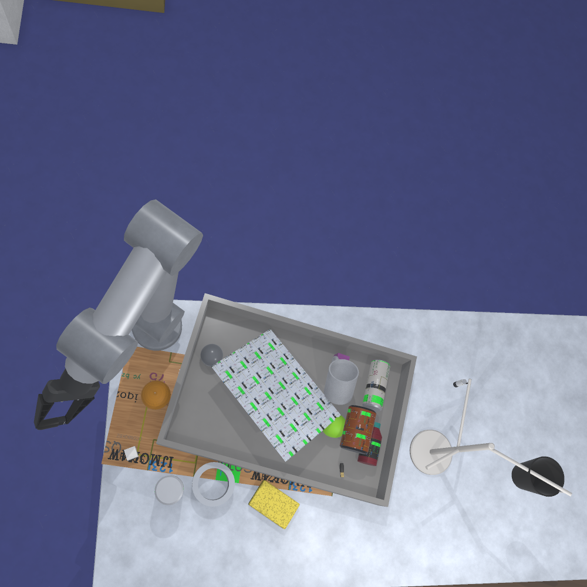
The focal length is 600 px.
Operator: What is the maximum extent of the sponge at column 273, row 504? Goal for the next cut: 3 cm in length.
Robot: approx. 11 cm
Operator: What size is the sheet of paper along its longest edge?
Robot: approx. 30 cm
